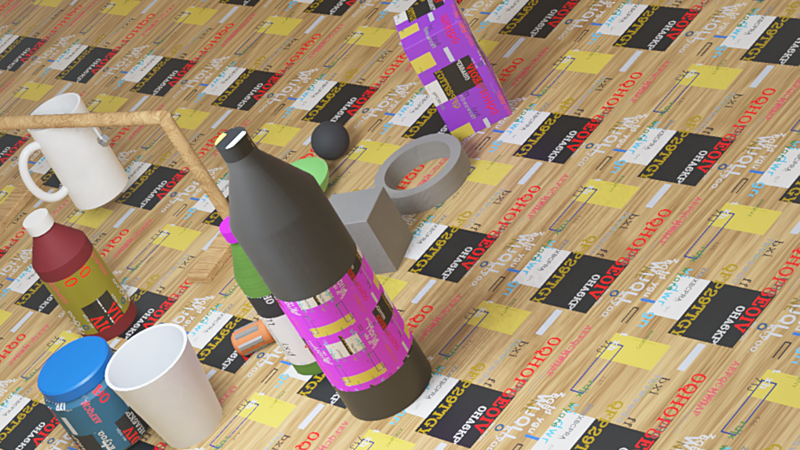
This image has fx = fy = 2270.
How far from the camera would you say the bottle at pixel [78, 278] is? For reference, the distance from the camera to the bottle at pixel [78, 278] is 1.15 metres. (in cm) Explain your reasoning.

Depth ≈ 115.0 cm (as stated)
Answer: 115.0 cm
